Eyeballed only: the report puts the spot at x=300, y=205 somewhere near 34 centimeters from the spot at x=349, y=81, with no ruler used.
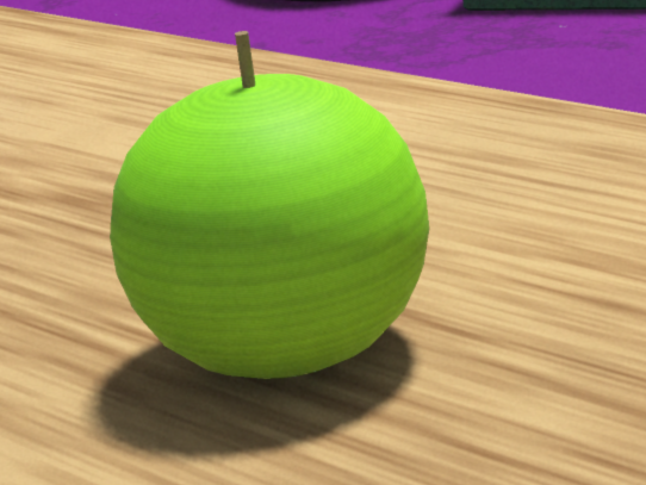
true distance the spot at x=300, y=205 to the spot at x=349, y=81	21.1 centimeters.
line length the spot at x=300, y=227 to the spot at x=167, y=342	3.9 centimeters.
